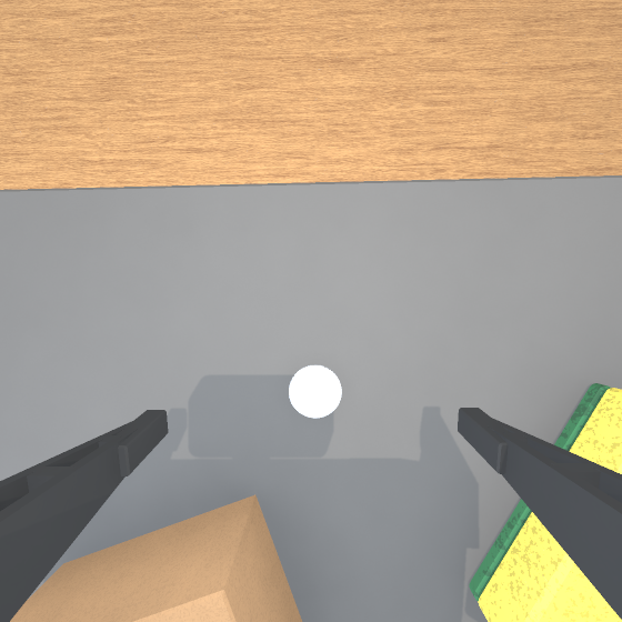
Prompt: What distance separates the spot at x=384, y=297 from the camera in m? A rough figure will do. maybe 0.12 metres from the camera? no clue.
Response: 0.13 metres

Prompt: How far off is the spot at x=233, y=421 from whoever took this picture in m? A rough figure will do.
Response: 0.13 metres

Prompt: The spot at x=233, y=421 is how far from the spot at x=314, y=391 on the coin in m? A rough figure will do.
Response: 0.04 metres

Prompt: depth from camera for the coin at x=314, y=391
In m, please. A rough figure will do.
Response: 0.13 metres

